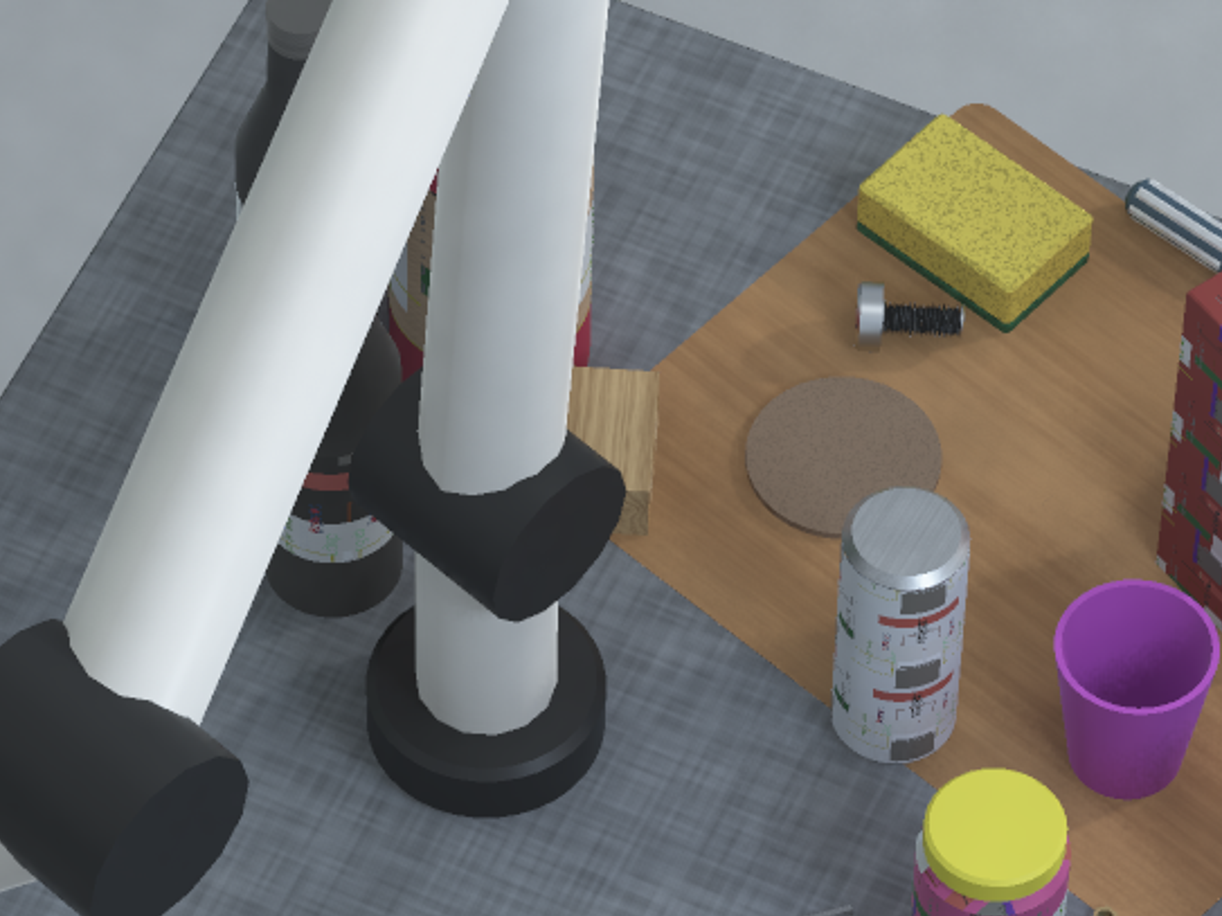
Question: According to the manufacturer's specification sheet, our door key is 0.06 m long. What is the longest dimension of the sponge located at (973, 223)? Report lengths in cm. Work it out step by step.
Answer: Distance: about 376.5 cm
Edge pixels: (887, 162), (1061, 283)
Size in pixels = sqrt((1061 - 887)^2 + (283 - 162)^2) = 212 px
Focal length: about 8600 px
True size = distance * size in pixels / focal length = 376.5 * 212 / 8600 = 9.3 cm
